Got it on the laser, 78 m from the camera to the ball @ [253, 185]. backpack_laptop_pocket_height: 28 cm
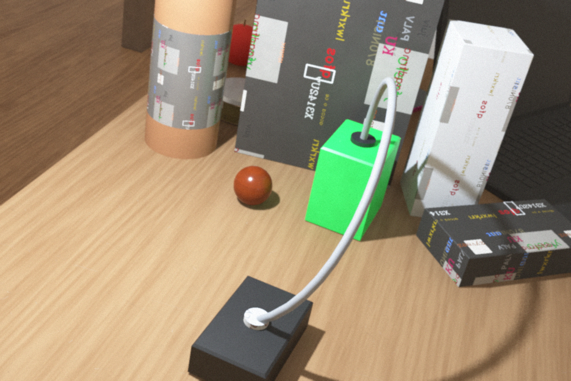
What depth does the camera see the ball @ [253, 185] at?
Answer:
I think there's been a mix-up: it looks like 78 cm, not 78 m.
